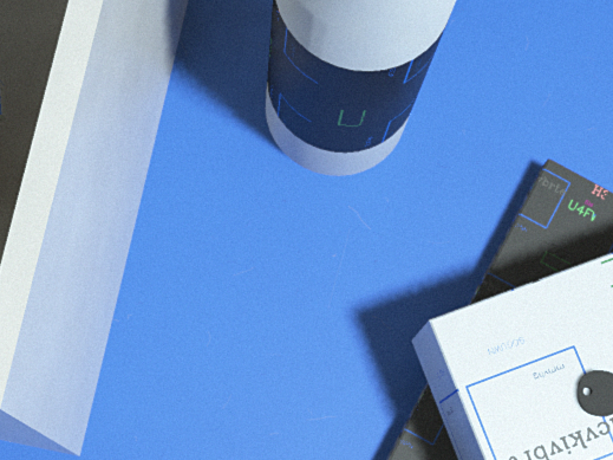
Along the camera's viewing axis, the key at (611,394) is 0.57 m out.
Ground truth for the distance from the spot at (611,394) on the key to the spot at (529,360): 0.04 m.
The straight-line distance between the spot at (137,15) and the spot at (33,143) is 0.12 m.
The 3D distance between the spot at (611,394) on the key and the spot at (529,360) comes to 0.04 m.
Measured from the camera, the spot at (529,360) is 0.58 m away.
